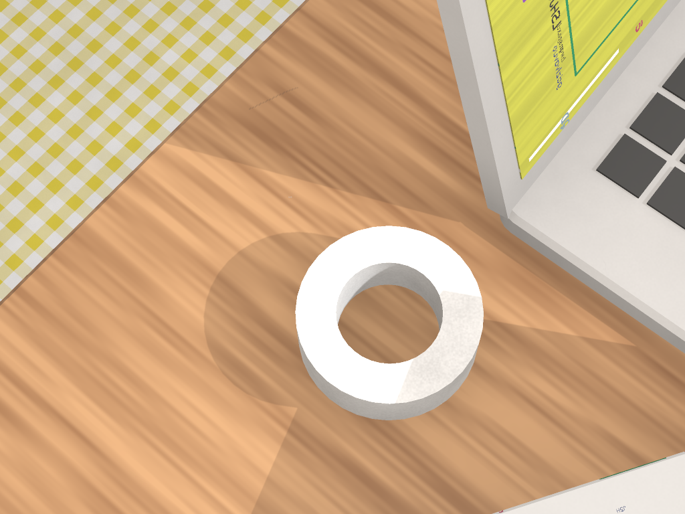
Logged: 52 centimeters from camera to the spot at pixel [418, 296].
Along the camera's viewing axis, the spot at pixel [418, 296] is 52 centimeters out.
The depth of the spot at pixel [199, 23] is 148 centimeters.
